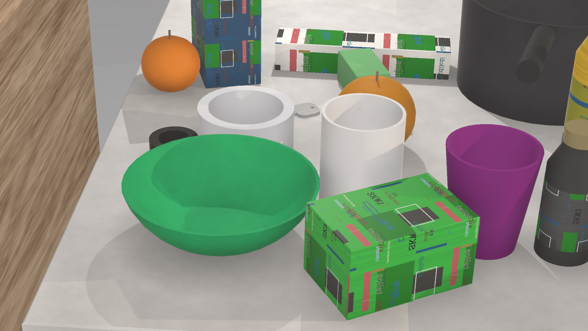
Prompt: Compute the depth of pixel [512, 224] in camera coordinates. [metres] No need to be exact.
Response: 0.92

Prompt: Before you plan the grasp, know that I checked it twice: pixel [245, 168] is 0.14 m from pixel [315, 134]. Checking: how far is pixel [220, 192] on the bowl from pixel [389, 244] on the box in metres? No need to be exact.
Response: 0.23

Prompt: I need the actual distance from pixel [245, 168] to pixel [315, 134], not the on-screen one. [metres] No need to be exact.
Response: 0.14

